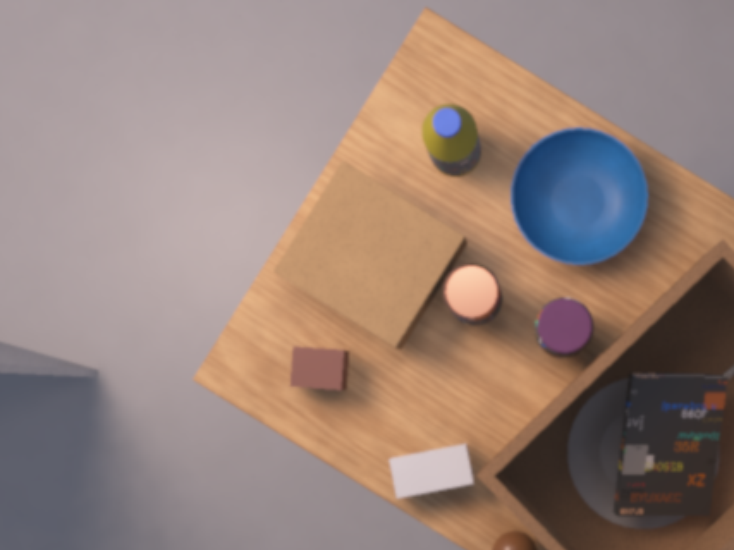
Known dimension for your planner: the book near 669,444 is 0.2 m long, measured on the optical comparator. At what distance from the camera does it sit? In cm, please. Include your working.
Physical span = 20.0 cm (as stated)
Edges: (662, 514), (678, 373)
Apparent span = √((678 − 662)² + (514 − 373)²) = 142 px
Focal length ≈ 1420 px
Depth = focal length × physical span ÷ apparent span = 1420 × 20.0 ÷ 142 = 200.0 cm
